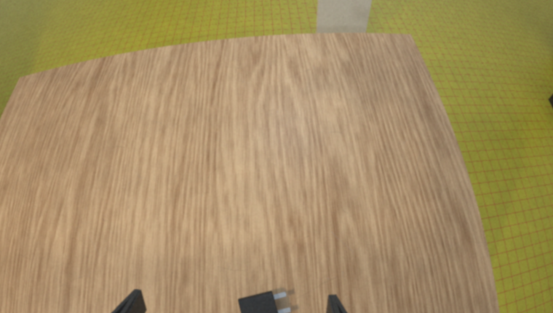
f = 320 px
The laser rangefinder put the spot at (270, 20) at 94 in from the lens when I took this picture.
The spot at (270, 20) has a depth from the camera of 94 in.
